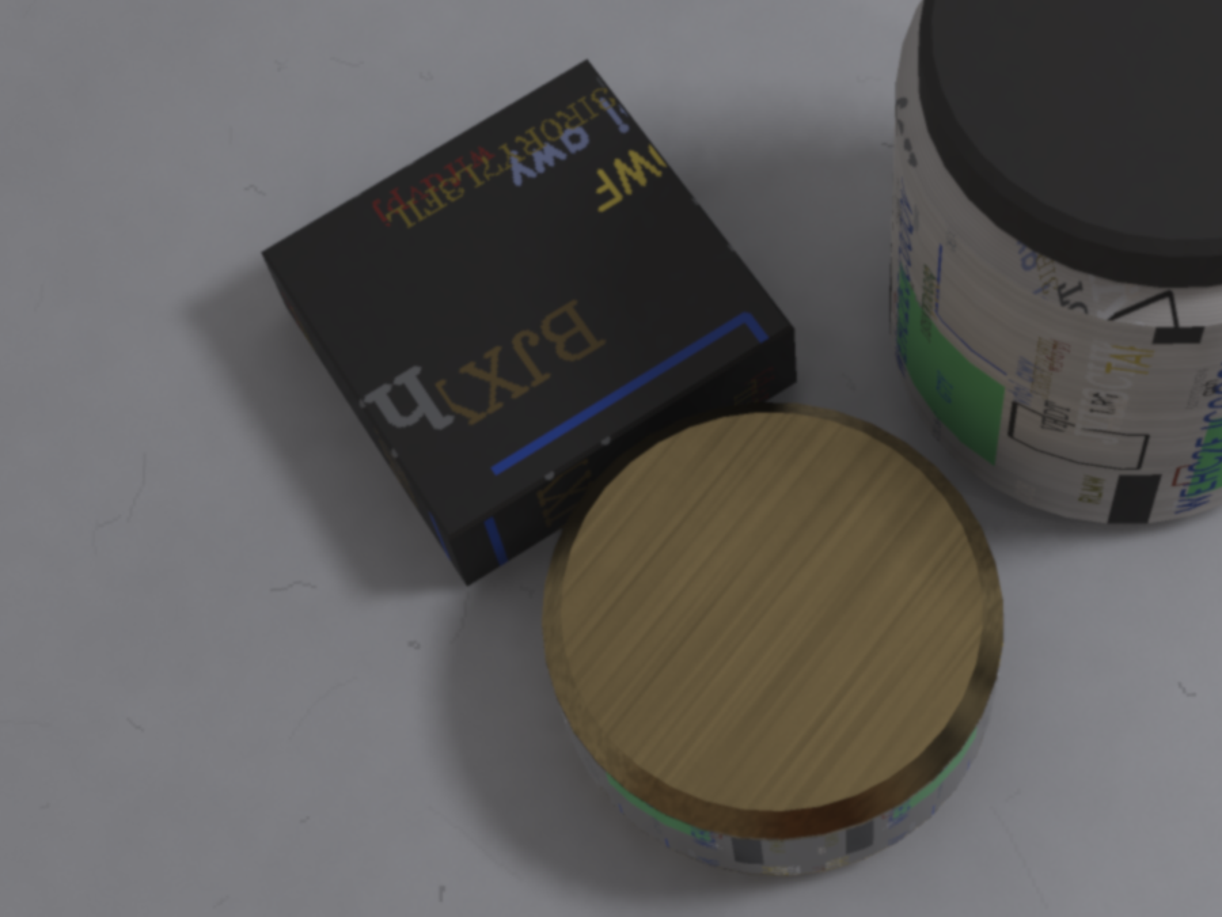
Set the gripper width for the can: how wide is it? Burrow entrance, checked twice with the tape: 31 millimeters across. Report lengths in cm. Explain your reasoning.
Distance from the camera ≈ 45.1 cm
Edge pixels: (543, 639), (1002, 639)
Apparent size = 1002 − 543 = 459 px
Focal length ≈ 2460 px
True size = distance from the camera × apparent size / focal length = 45.1 × 459 / 2460 = 8.4 cm
